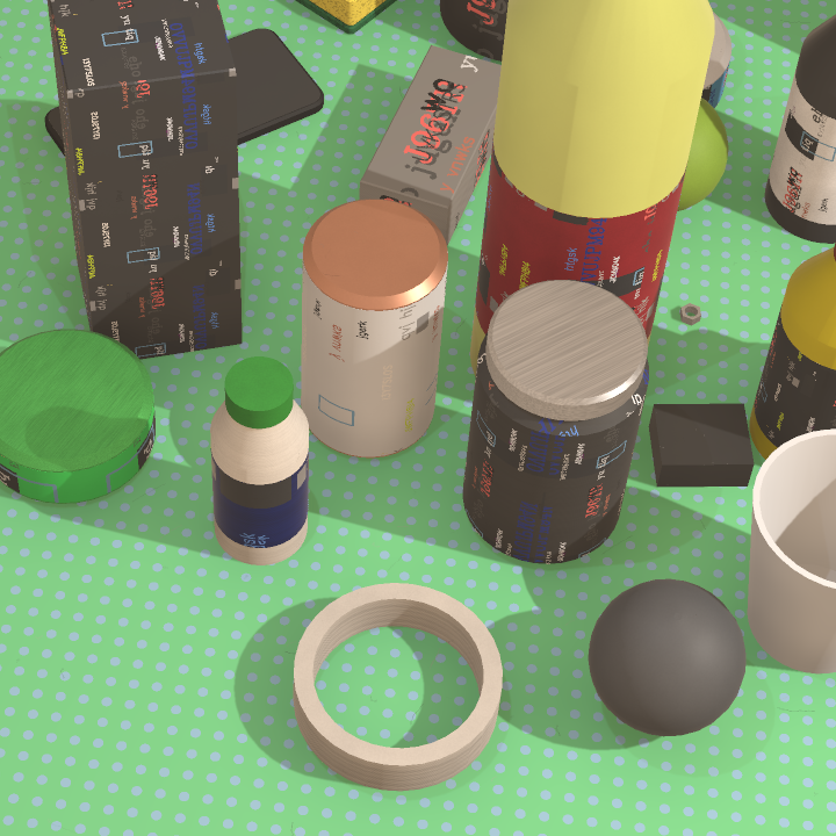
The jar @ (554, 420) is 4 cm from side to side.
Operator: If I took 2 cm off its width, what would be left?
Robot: 2 cm
